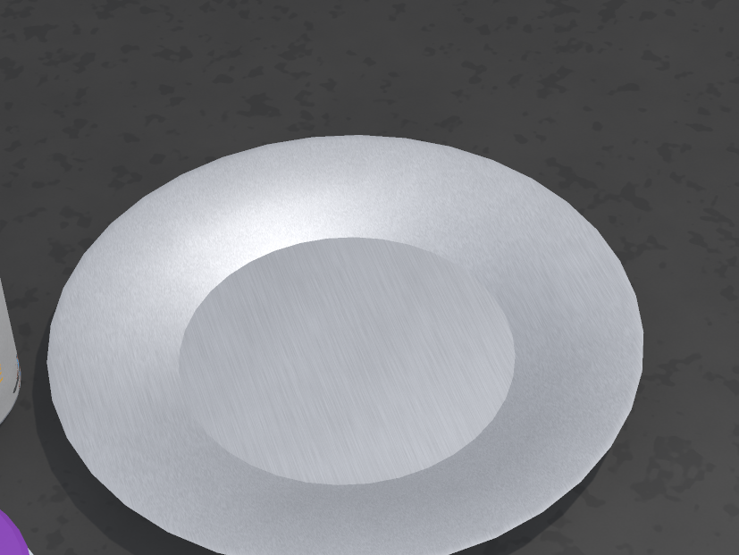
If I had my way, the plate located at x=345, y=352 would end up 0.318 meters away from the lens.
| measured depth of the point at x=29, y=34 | 0.906 meters |
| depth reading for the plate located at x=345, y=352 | 0.75 meters |
